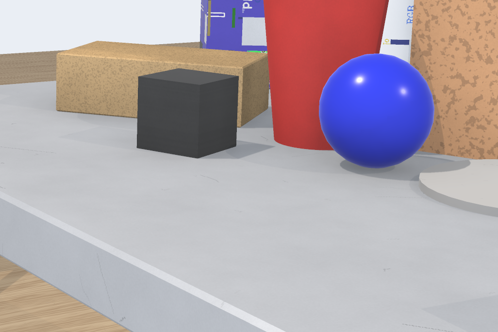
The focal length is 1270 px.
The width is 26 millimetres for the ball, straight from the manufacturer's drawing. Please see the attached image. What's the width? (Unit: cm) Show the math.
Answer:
Physical size = 2.6 cm, as given
No estimate is needed, so the answer is 2.6 cm.
